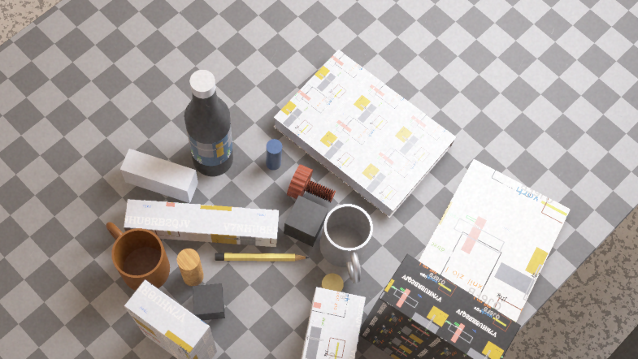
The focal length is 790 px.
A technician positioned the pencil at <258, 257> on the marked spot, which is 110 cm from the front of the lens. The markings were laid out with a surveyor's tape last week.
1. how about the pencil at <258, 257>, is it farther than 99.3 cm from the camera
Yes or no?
Yes
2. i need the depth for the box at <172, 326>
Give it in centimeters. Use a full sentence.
The depth of the box at <172, 326> is 89.4 cm.
